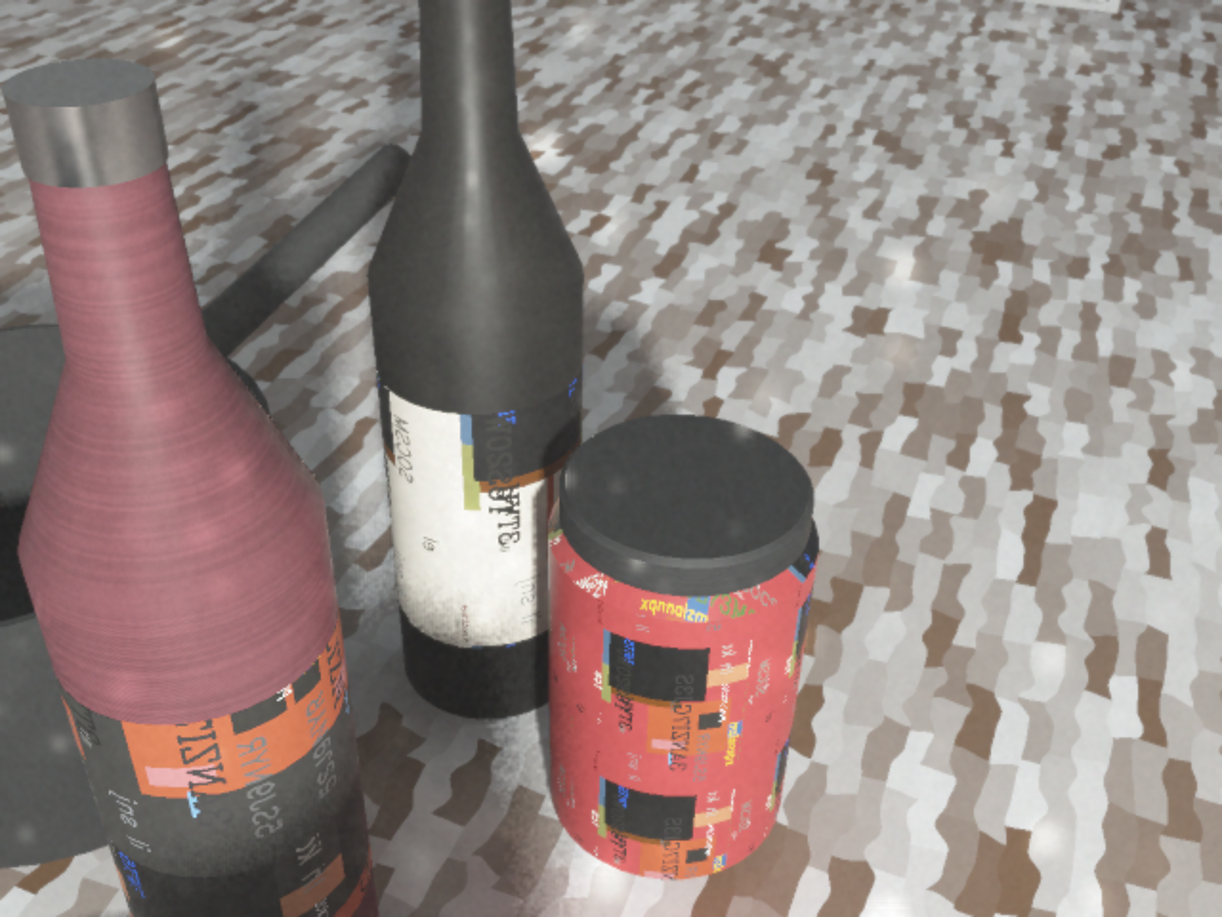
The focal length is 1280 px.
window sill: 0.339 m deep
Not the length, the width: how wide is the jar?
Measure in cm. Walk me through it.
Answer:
Distance ≈ 42.5 cm
Edge pixels: (548, 646), (802, 646)
Size in pixels = 802 - 548 = 254 px
Physical size = distance * size in pixels / focal length = 42.5 * 254 / 1280 = 8.4 cm
